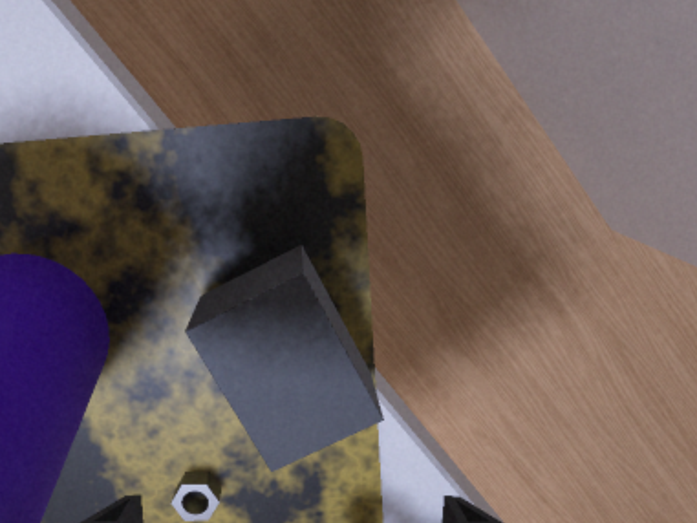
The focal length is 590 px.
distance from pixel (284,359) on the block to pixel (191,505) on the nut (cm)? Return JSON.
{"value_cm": 9}
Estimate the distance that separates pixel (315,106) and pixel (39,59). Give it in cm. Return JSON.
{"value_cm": 65}
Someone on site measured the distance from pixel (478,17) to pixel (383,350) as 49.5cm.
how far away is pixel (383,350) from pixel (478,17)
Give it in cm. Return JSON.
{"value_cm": 49.5}
